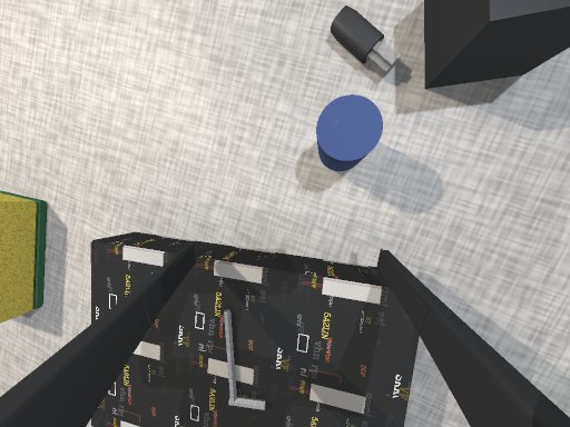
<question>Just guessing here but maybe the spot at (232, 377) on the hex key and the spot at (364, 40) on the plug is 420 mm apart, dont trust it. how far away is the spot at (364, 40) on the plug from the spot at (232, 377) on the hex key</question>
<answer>approx 214 mm</answer>
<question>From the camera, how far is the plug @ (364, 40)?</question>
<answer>Somewhere near 120 mm.</answer>
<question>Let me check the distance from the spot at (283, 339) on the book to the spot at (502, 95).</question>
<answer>It's about 191 mm.</answer>
